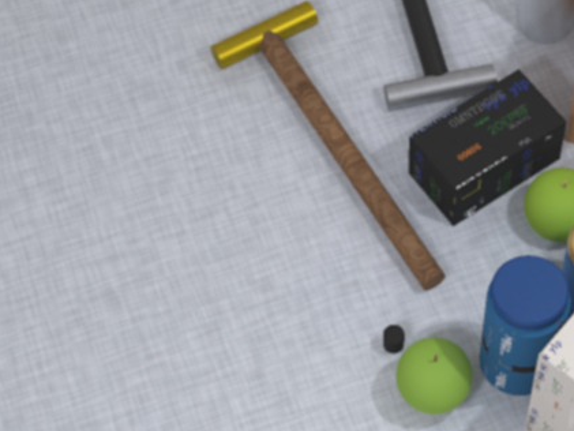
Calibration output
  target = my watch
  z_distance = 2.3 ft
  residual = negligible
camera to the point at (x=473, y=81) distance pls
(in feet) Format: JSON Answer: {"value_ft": 5.4}
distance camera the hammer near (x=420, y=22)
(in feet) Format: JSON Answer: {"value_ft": 5.5}
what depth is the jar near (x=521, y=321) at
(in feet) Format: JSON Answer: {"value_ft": 4.5}
